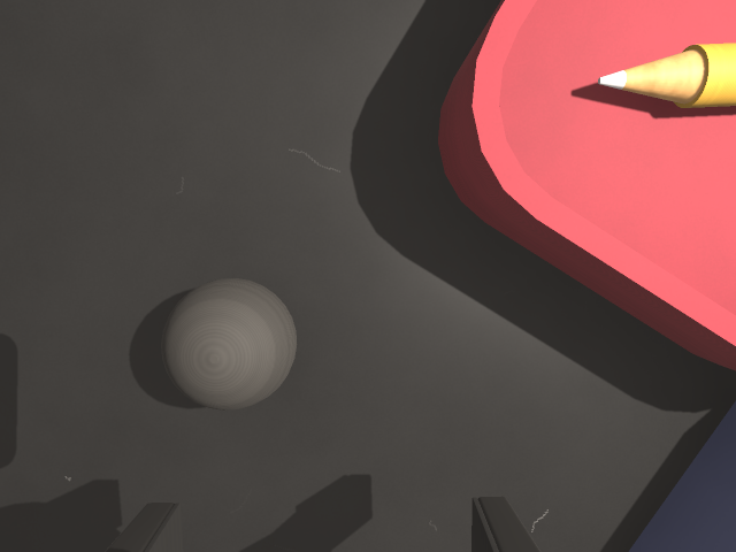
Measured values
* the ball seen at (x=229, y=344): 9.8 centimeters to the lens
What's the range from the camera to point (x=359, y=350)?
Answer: approximately 12.8 centimeters
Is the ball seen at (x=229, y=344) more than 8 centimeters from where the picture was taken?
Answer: yep
